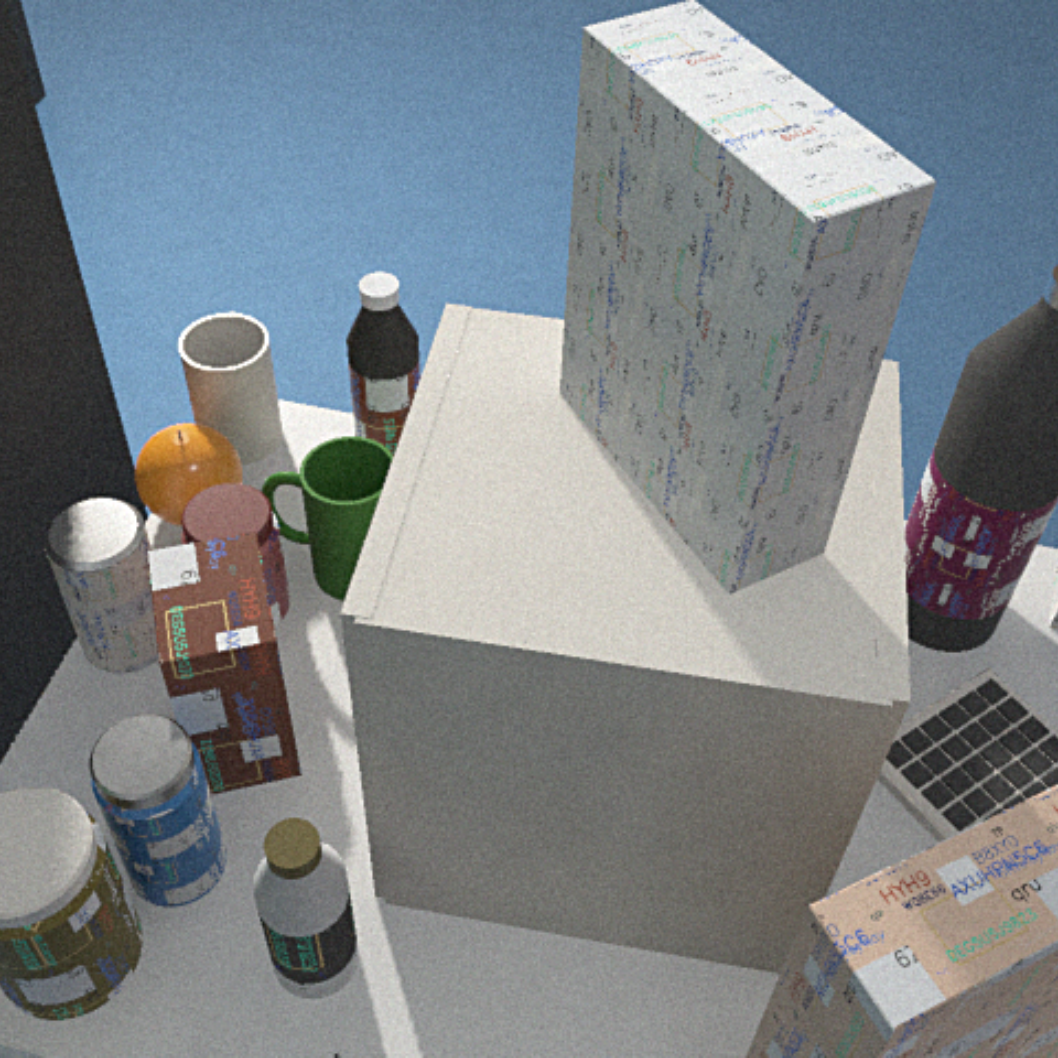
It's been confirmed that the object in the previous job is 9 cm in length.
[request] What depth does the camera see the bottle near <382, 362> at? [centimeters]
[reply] 99.2 cm
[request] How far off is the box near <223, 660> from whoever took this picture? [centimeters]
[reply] 77.4 cm
